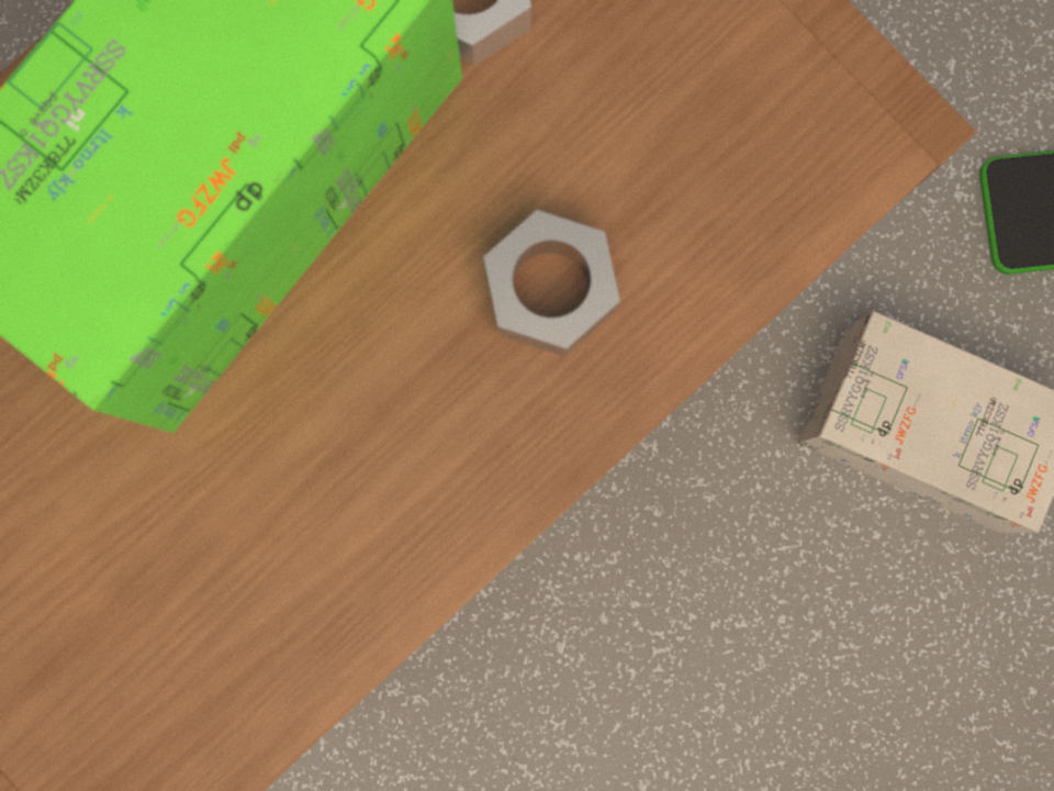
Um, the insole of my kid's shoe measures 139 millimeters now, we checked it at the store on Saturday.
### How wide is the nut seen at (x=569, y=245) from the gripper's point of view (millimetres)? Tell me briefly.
I'd say 32 millimeters.

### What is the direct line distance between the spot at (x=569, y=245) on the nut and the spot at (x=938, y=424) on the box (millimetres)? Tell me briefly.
Somewhere around 440 millimeters.

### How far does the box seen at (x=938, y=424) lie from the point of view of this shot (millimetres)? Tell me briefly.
I'd say 750 millimeters.

